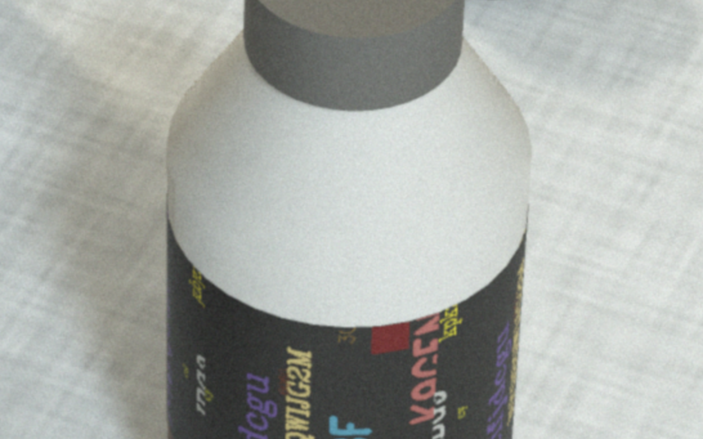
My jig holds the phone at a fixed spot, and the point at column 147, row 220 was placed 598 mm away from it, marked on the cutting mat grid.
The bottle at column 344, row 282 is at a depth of 506 mm.
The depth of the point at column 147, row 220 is 598 mm.
